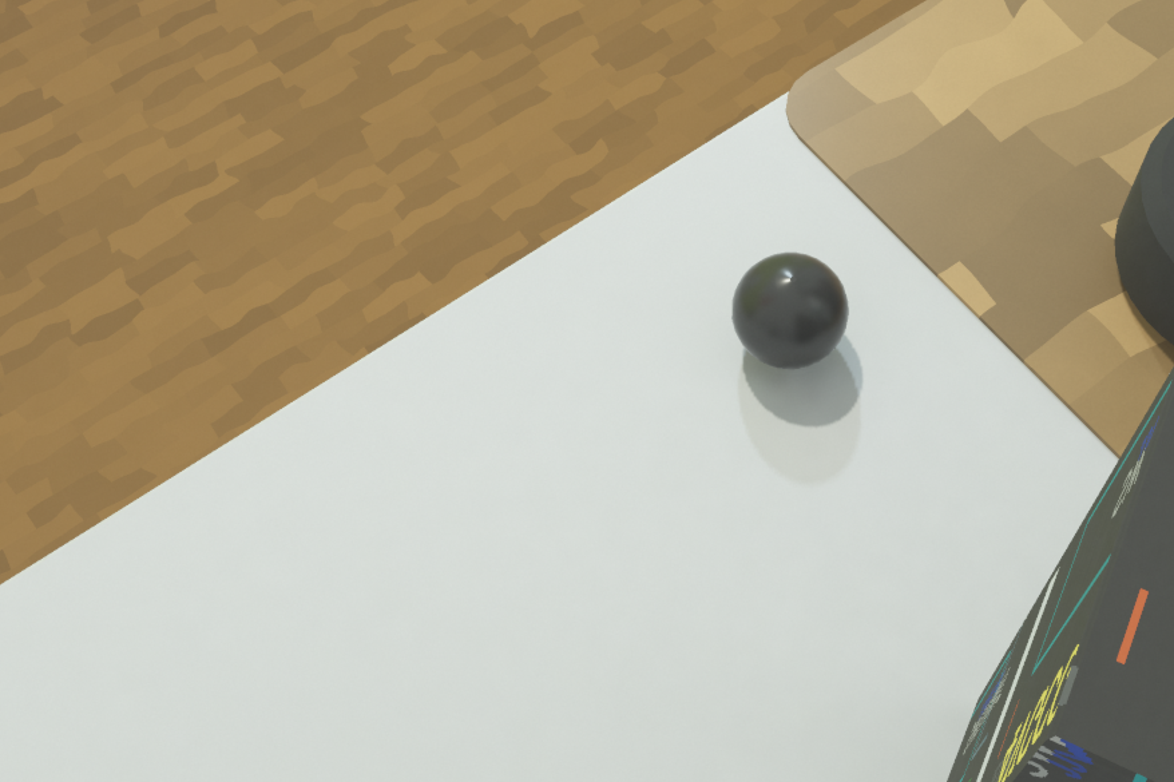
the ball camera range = 35 cm
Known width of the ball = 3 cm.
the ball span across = 3 cm
